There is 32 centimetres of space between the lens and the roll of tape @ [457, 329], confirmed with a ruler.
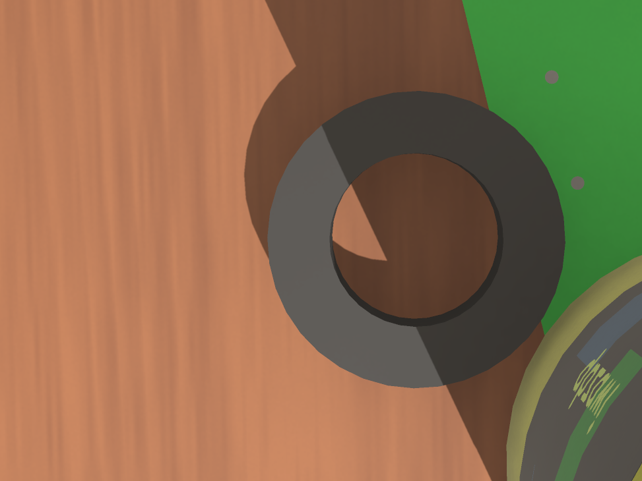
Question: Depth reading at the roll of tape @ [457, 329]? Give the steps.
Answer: Depth = 32.0 cm (as stated)
There's nothing to calculate: the depth is 32.0 cm.
